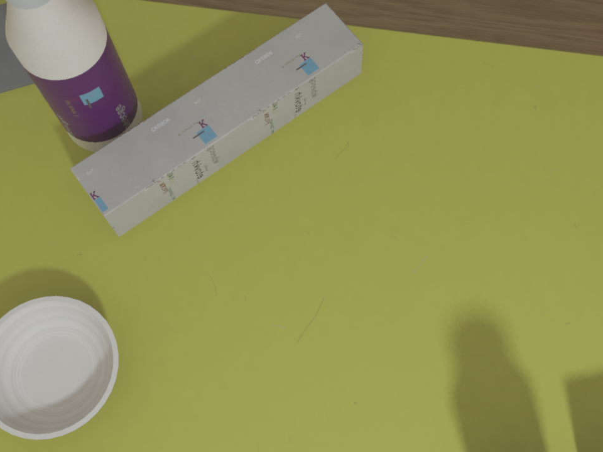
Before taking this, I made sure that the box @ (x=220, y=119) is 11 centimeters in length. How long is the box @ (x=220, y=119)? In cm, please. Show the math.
True size = 11.0 cm, as given
So the length is 11.0 cm.
